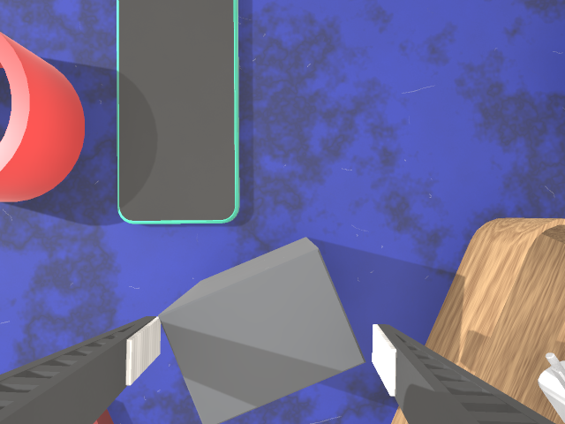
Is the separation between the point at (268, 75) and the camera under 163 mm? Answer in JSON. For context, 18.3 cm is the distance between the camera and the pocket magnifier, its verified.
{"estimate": false}
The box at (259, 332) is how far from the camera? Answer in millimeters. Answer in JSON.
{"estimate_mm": 141}
